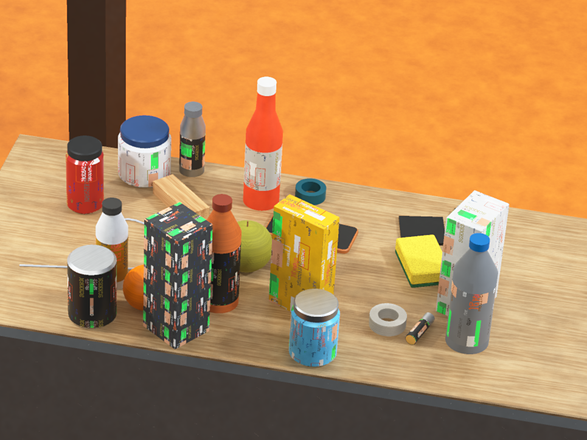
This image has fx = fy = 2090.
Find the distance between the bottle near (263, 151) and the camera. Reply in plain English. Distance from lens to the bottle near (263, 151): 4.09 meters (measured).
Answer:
The stated value is 4.09 meters.
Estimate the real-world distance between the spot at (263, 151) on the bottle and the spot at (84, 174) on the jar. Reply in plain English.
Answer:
It comes to 0.35 meters.
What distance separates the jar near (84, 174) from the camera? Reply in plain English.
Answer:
4.07 meters.
